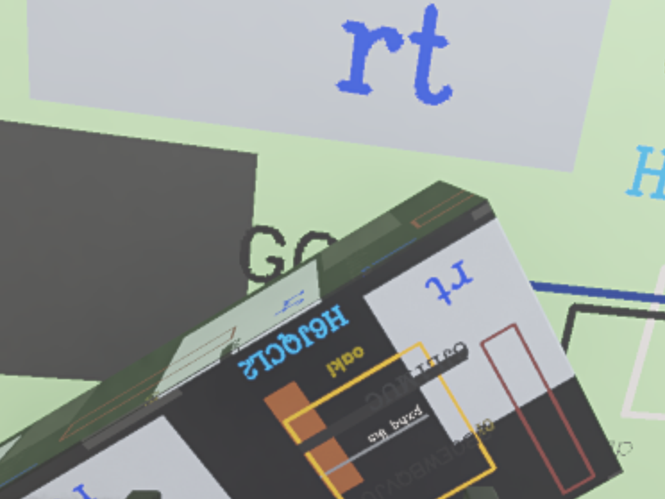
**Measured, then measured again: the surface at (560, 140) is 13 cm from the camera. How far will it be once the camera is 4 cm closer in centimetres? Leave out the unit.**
9

